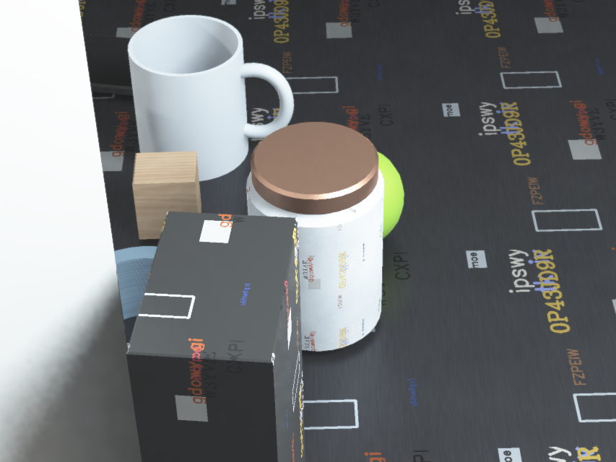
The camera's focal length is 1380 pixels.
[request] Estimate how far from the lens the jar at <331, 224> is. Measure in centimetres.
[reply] 79.3 centimetres
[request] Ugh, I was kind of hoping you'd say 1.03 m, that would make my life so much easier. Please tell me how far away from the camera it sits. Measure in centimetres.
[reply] 79.3 centimetres
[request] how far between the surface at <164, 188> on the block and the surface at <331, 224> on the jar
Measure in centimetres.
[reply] 17.2 centimetres
